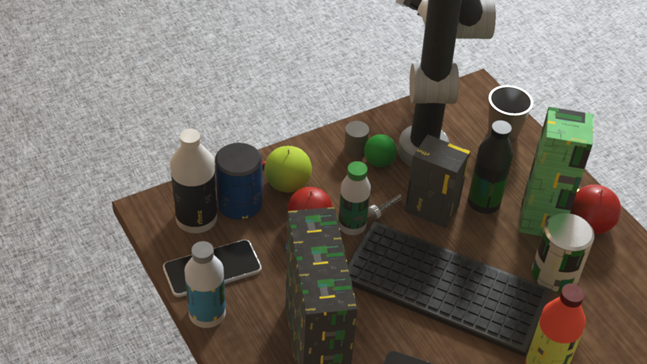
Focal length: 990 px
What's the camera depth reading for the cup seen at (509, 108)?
The camera is 1.76 m from the cup seen at (509, 108).

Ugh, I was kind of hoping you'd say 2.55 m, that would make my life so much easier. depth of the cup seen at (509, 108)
It's about 1.76 m away.

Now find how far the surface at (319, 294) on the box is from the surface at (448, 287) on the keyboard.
~0.33 m

